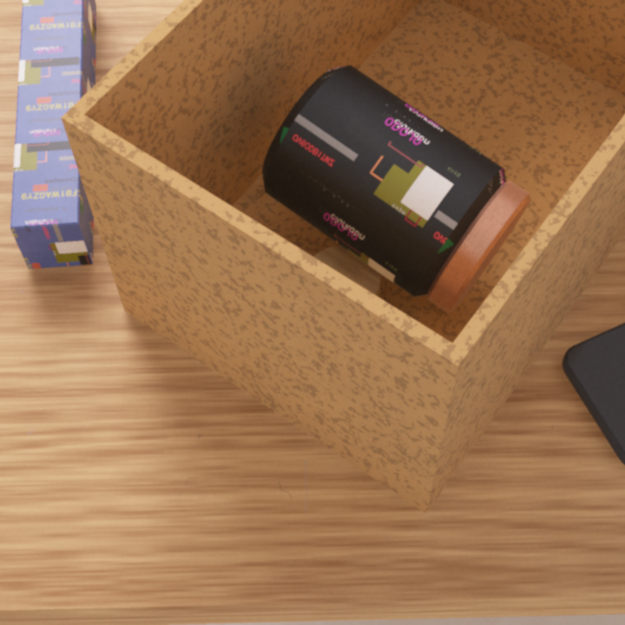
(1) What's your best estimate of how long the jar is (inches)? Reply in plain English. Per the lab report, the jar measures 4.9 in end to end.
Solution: The span of the jar along its longest direction is 4.9 in.
